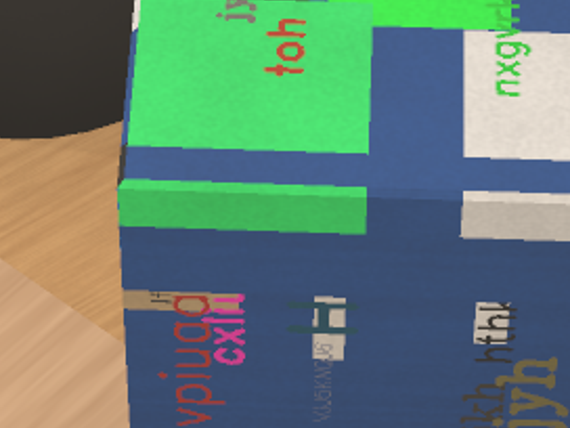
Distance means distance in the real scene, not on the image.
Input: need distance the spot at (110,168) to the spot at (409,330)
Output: 220 millimetres
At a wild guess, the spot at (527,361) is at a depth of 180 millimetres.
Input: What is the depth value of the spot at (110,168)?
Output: 600 millimetres
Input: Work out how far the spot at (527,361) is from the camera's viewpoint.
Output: 389 millimetres
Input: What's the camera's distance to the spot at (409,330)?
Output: 385 millimetres
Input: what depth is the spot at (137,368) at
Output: 393 millimetres
